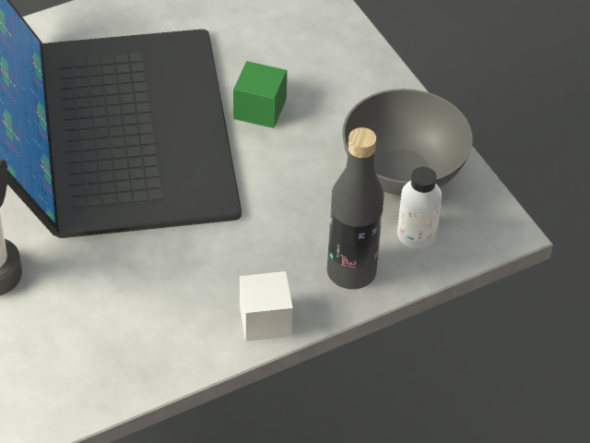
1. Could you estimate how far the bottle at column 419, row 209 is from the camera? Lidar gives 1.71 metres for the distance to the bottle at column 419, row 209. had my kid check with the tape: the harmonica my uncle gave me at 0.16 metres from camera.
1.71 metres.
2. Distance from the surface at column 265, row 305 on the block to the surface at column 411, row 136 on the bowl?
Approximately 0.31 metres.
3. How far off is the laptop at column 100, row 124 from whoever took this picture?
Approximately 1.85 metres.
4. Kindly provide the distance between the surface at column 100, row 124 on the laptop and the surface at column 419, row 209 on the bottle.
Approximately 0.38 metres.
